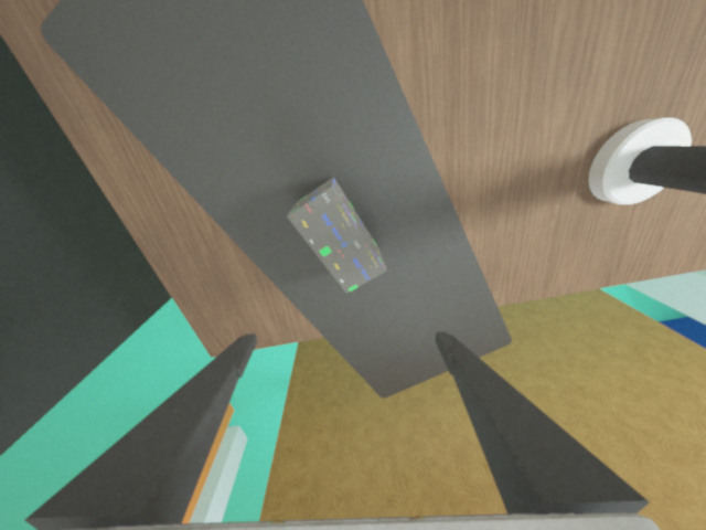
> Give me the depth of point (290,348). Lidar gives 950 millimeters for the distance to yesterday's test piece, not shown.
1561 millimeters.
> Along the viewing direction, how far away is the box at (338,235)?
249 millimeters.
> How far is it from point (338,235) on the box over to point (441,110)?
173 millimeters.
